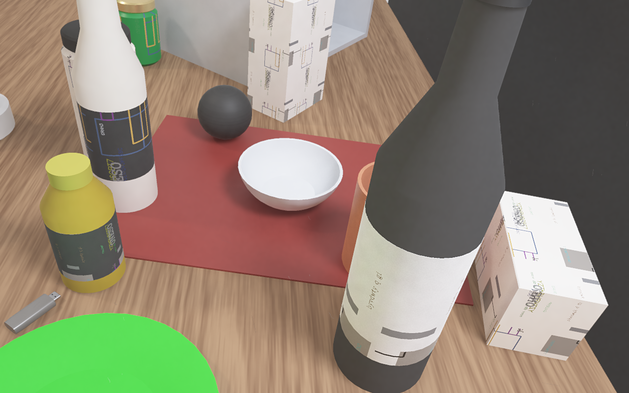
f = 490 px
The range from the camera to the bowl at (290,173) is 567 millimeters.
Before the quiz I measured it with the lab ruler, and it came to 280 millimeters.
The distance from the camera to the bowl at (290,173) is 280 millimeters.
